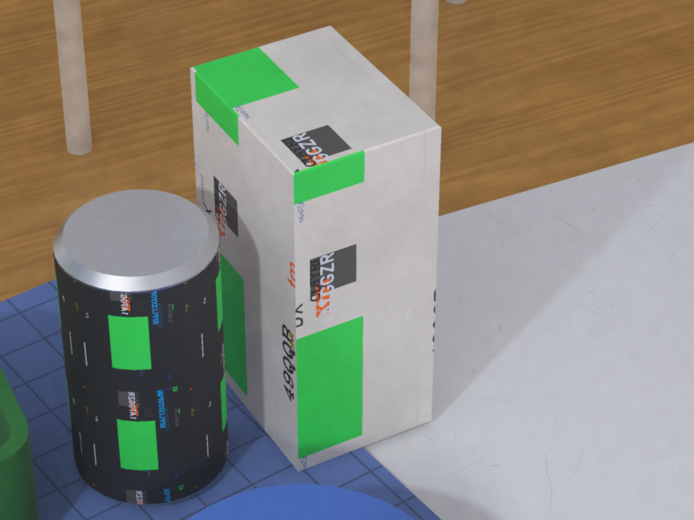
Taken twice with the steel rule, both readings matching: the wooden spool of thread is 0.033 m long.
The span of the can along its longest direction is 0.133 m.
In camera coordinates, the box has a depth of 0.851 m.
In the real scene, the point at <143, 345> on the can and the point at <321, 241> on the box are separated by 0.081 m, point to point.
